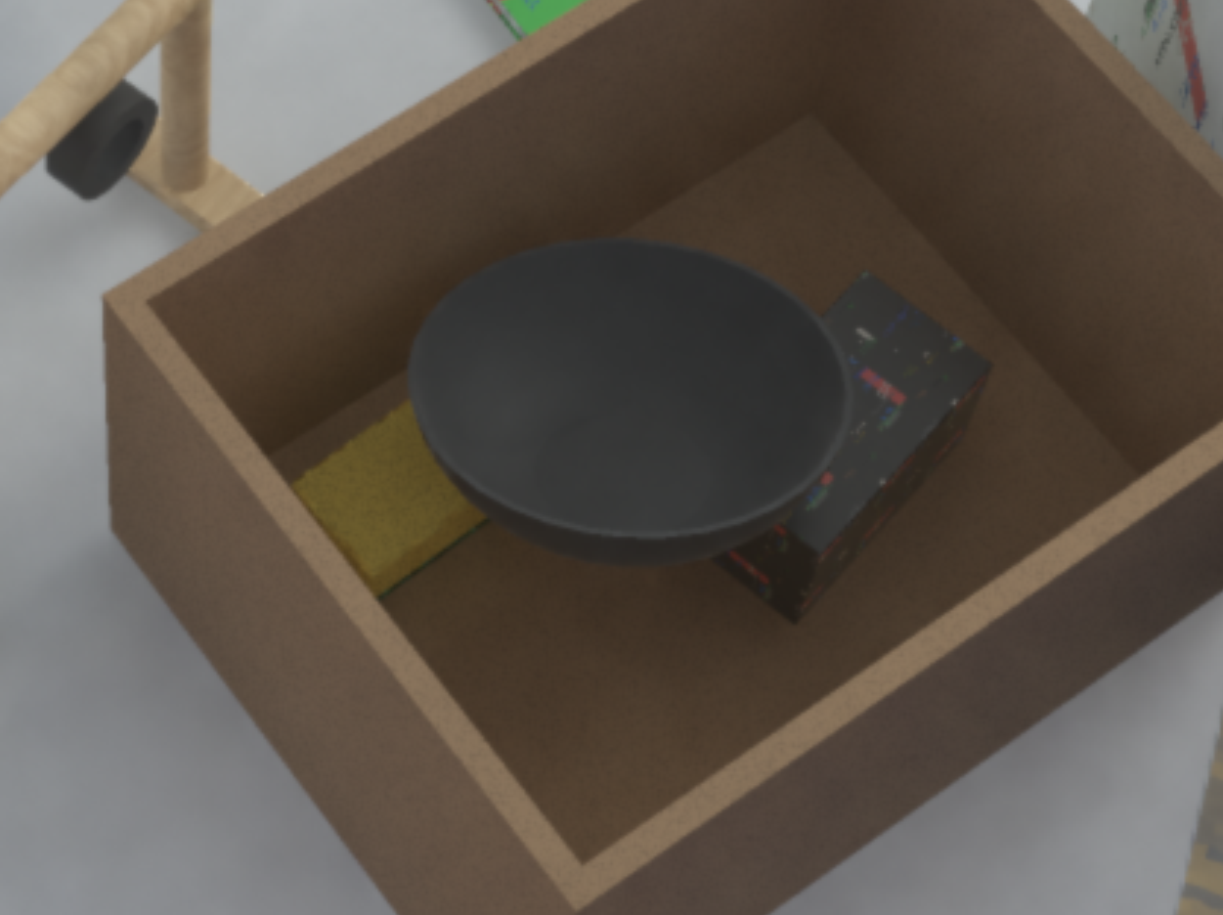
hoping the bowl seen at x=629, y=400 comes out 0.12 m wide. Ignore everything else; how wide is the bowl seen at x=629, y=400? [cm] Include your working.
Distance from the camera ≈ 151.9 cm
Edge pixels: (412, 401), (851, 401)
Size in the image = 851 - 412 = 439 px
Focal length ≈ 3700 px
True size = distance from the camera · size in the image / focal length = 151.9 · 439 / 3700 = 18.0 cm
